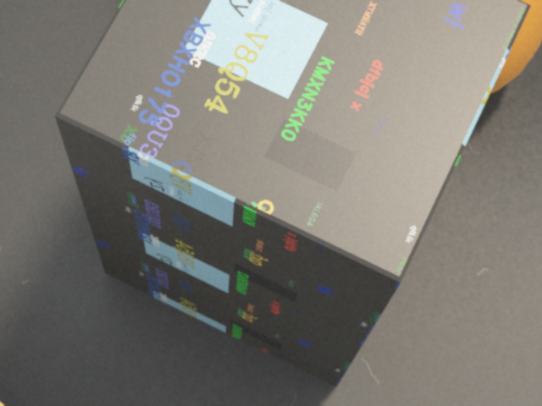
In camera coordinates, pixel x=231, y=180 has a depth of 24.7cm.
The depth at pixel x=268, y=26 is 25.7cm.
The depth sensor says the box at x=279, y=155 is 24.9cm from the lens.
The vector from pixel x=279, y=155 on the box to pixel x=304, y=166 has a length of 0.6cm.
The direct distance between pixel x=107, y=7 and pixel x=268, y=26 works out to 15.3cm.
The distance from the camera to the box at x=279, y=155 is 24.9cm.
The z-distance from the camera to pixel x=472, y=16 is 26cm.
